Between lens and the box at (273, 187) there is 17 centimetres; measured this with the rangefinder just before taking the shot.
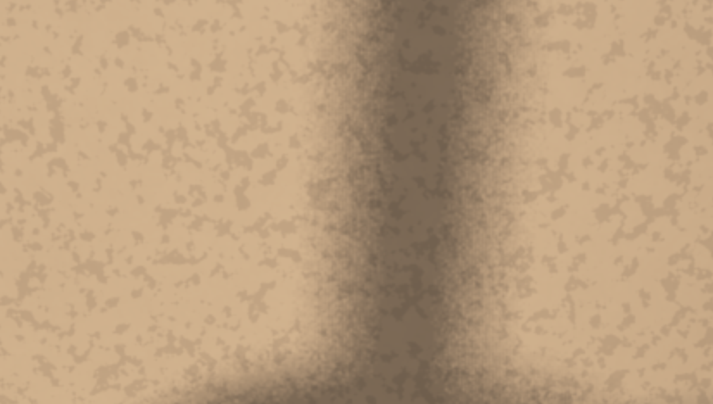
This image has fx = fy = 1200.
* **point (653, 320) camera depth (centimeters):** 18
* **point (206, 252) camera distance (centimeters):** 17
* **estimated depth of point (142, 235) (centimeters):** 17
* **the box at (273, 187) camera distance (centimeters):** 17
